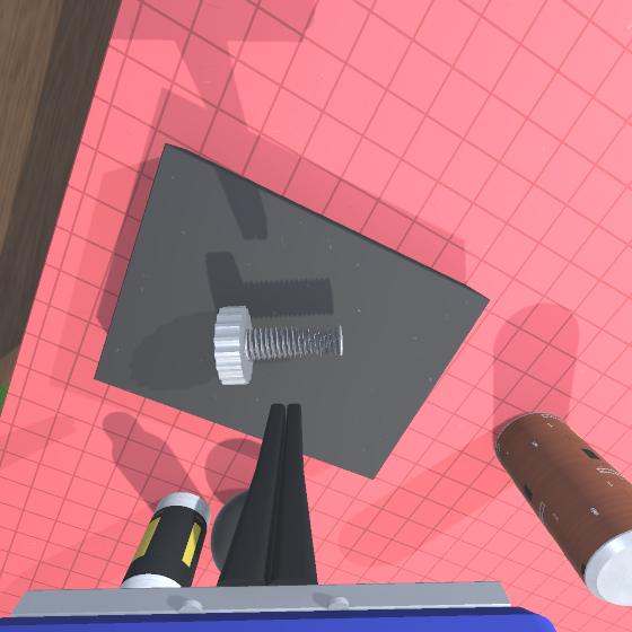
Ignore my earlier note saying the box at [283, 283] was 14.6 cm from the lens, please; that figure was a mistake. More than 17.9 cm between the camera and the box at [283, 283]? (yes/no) yes
